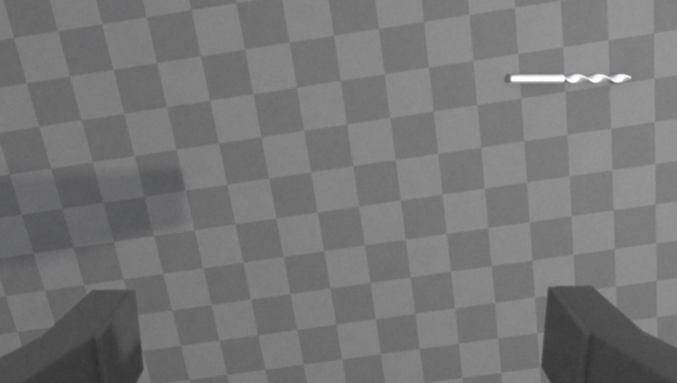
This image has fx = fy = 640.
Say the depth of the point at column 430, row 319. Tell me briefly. About 12.7 inches from the camera.
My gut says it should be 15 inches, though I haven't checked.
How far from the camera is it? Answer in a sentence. The point at column 430, row 319 sits about 12.7 inches away.
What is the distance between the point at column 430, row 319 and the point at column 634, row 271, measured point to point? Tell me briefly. Looks like 4.1 inches.
